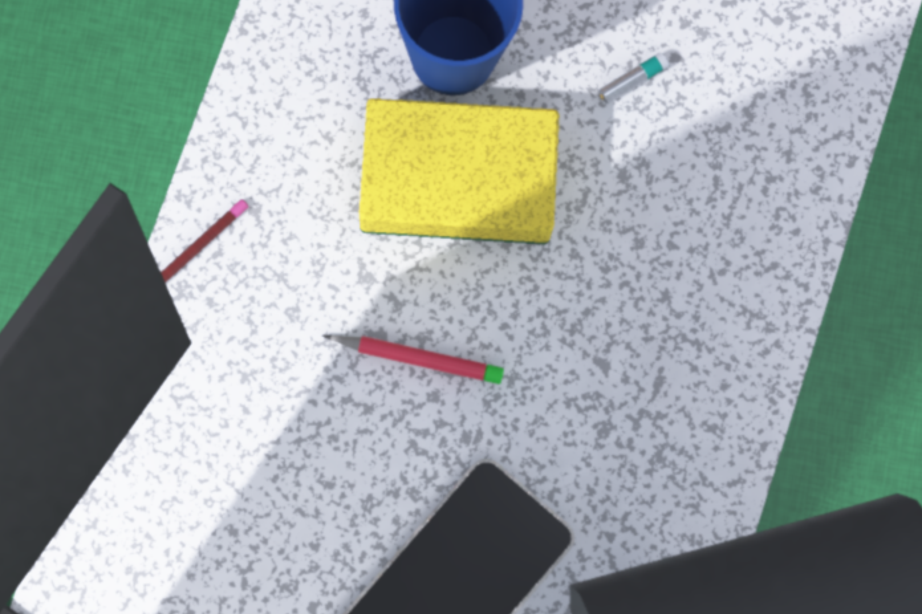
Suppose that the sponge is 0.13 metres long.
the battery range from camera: 1.7 metres
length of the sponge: 0.13 metres
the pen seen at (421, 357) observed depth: 1.65 metres
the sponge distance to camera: 1.65 metres
